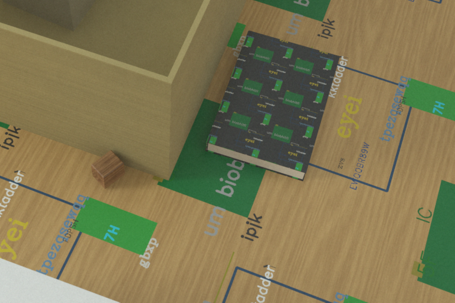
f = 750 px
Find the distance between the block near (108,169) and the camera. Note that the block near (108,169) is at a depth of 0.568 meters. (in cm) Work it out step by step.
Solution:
Depth = 56.8 cm (given)
There's nothing to calculate: the depth is 56.8 cm.
